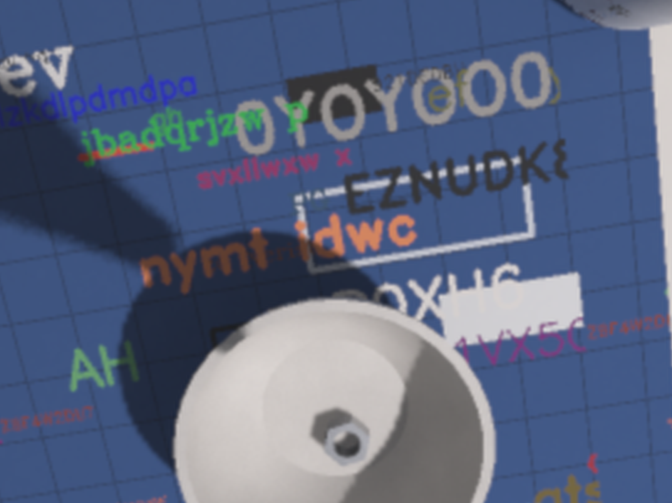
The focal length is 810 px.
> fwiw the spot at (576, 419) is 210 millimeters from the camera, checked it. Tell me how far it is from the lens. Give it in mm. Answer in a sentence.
The answer is 210 millimeters.
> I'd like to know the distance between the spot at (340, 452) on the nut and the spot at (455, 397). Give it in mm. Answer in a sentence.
It comes to 34 millimeters.
